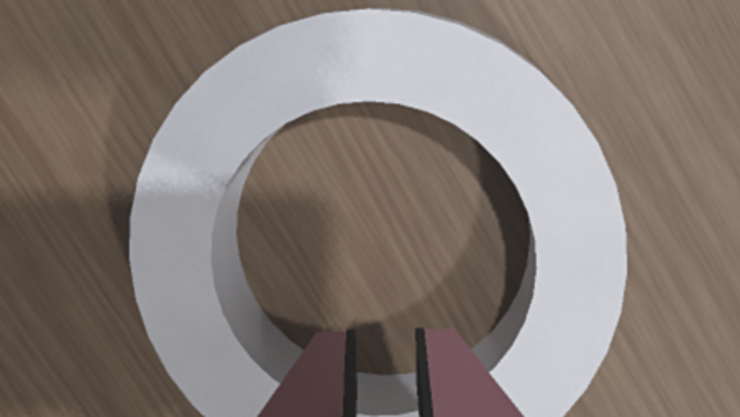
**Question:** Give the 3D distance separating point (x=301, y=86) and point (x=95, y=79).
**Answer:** About 0.063m.

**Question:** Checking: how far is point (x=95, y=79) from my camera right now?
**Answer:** About 0.23m.

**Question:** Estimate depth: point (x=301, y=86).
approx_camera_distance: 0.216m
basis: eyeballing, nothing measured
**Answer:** About 0.201m.

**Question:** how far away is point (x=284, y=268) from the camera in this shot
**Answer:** About 0.237m.

